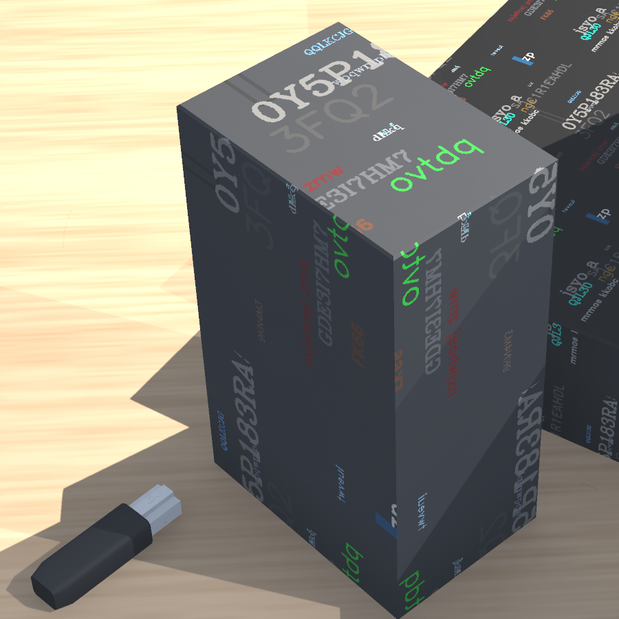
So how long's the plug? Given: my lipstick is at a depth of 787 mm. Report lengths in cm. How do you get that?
Depth ≈ 65.2 cm
Opposite edges: (38, 596), (173, 495)
Size in pixels = √((173 - 38)² + (596 - 495)²) = 169 px
Focal length ≈ 1920 px
Actual size = depth · size in pixels / focal length = 65.2 · 169 / 1920 = 5.7 cm
